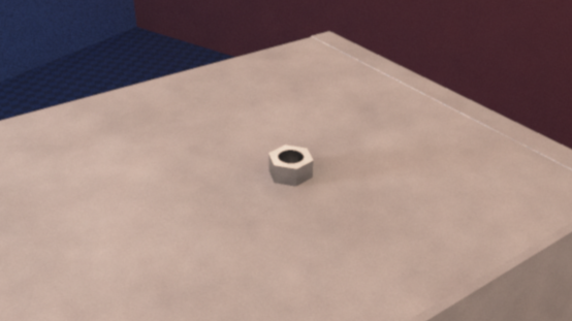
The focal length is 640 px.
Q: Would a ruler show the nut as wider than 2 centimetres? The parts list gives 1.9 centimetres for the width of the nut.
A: Nope.
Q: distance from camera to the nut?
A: 27.9 centimetres.
